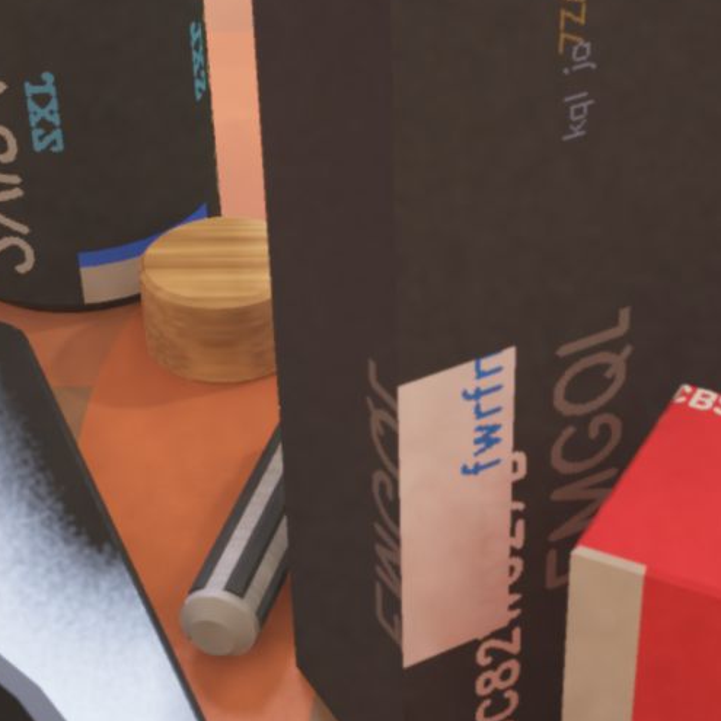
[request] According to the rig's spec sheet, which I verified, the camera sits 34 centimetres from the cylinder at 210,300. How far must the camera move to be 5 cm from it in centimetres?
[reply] 29
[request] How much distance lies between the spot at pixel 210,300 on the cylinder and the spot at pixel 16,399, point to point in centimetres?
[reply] 3.9
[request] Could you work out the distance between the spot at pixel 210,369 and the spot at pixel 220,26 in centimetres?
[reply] 16
